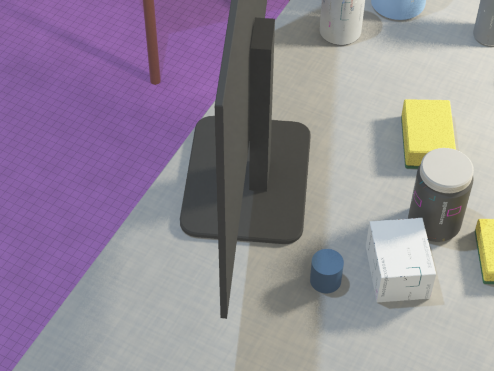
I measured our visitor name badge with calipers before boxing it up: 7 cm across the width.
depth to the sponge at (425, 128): 152 cm.
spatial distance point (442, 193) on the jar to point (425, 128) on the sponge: 18 cm.
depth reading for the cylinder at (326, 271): 137 cm.
